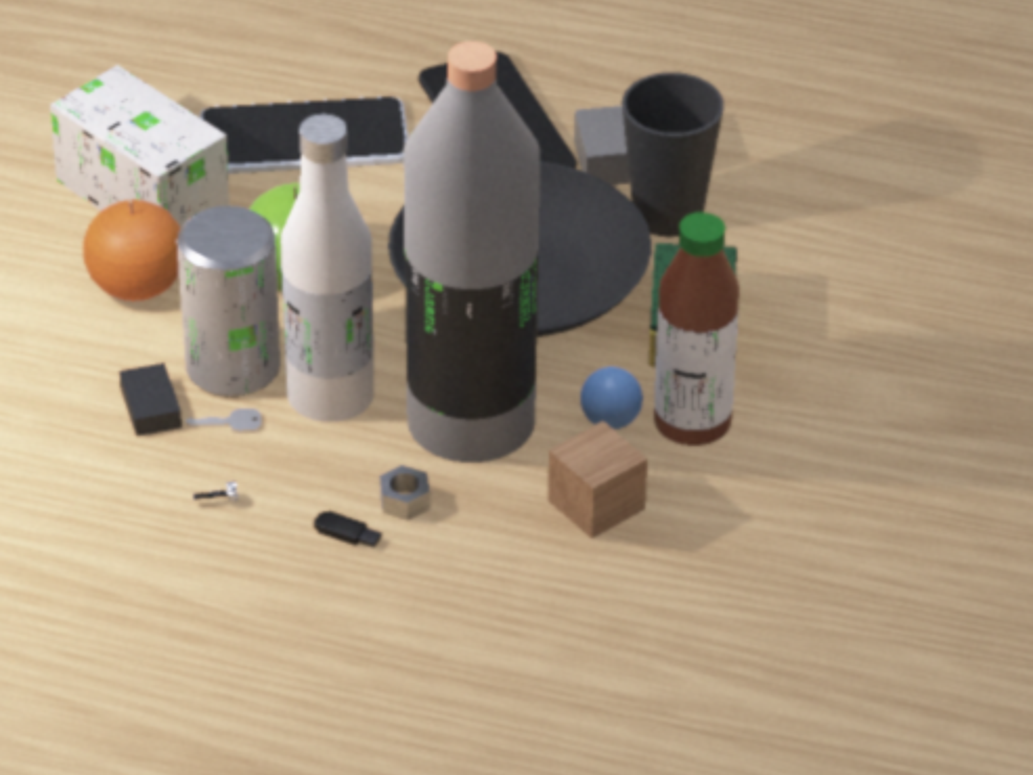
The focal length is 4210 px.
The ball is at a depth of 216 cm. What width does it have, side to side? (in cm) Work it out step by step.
Depth ≈ 216.0 cm (your figure)
Edge pixels: (581, 397), (642, 397)
Apparent span = 642 − 581 = 61 px
True span = depth × apparent span ÷ focal length = 216.0 × 61 ÷ 4210 = 3.1 cm
